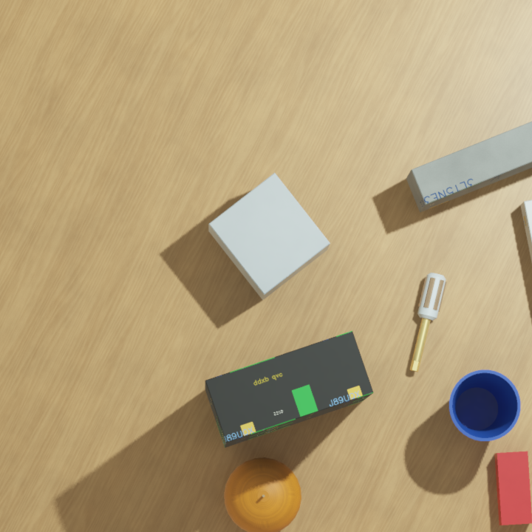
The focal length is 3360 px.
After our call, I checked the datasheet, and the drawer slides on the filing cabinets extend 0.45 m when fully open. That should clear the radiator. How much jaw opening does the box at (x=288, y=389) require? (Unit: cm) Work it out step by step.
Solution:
Distance from the camera ≈ 311.1 cm
Endpoints: (277, 356), (299, 422)
Span in the image = √((299 - 277)² + (422 - 356)²) = 70 px
Physical span = distance from the camera × span in the image / focal length = 311.1 × 70 / 3360 = 6.5 cm
